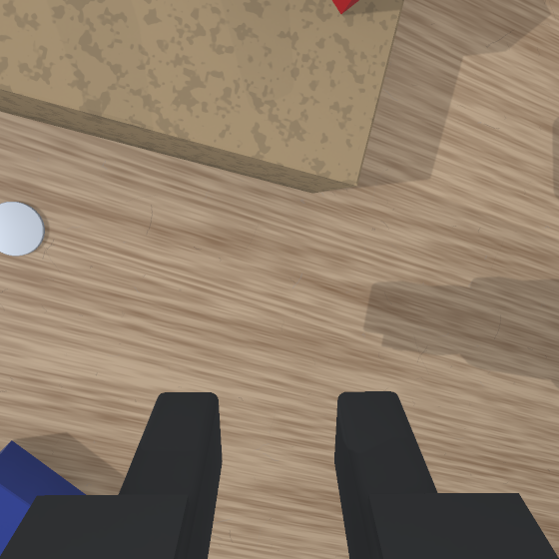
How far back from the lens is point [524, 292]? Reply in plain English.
The range from the camera to point [524, 292] is 20.9 cm.
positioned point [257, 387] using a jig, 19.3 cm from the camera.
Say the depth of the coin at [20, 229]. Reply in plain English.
The distance from the camera to the coin at [20, 229] is 16.5 cm.
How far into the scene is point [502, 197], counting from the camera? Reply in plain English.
The range from the camera to point [502, 197] is 20 cm.
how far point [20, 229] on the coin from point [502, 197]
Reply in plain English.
Going straight from point [20, 229] on the coin to point [502, 197] covers 19.9 cm.
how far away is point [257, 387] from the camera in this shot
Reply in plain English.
Point [257, 387] is at a depth of 19.3 cm.
